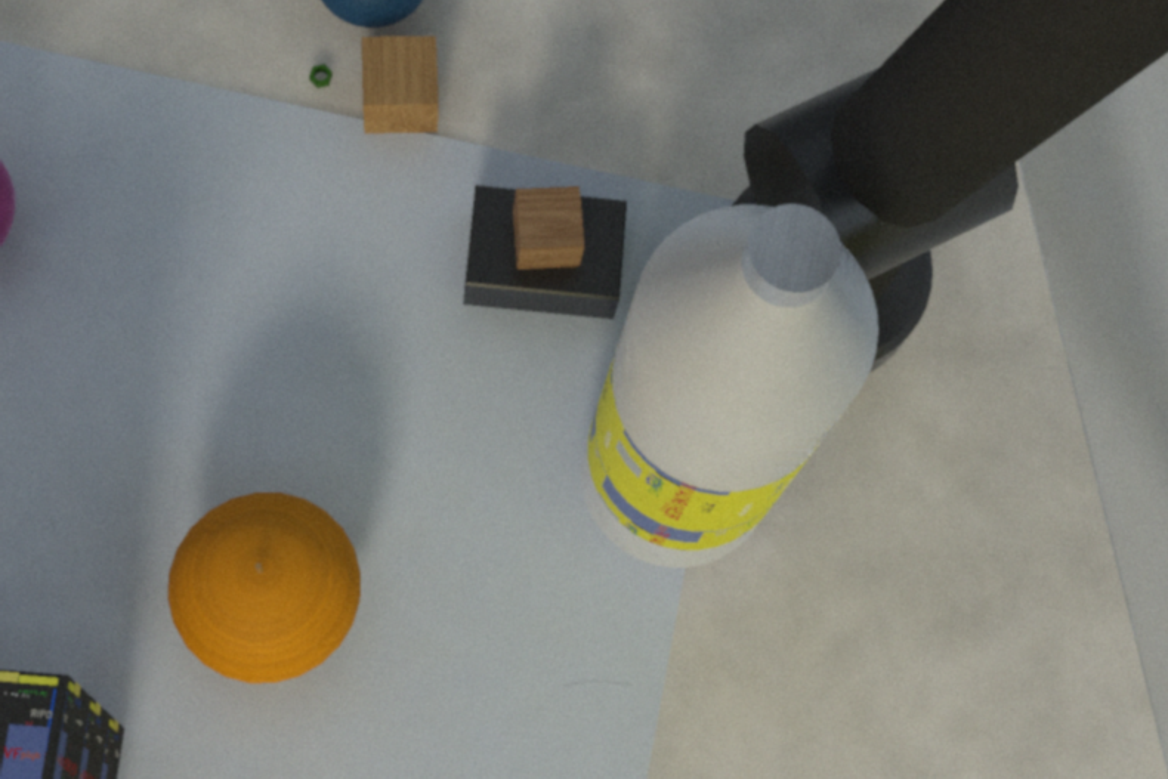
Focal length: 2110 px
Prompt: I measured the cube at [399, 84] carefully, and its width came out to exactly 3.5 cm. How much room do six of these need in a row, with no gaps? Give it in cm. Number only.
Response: 21

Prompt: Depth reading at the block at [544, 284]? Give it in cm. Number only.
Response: 98.9

